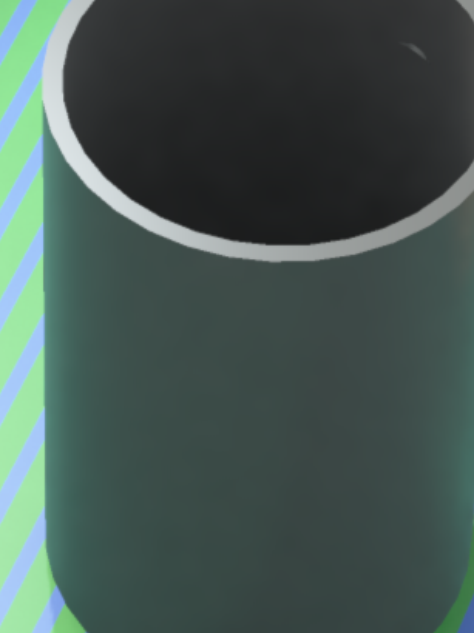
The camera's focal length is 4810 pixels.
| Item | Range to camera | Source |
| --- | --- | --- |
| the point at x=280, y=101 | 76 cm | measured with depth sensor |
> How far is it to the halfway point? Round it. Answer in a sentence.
It works out to 38 cm.
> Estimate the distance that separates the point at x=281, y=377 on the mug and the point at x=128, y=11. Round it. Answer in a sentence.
The point at x=281, y=377 on the mug and the point at x=128, y=11 are 6 cm apart.
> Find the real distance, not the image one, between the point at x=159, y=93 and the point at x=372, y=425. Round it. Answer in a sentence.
A string stretched from the point at x=159, y=93 to the point at x=372, y=425 would measure 7 cm.
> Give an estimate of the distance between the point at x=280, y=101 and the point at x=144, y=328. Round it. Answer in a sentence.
The straight-line distance between the point at x=280, y=101 and the point at x=144, y=328 is 7 cm.
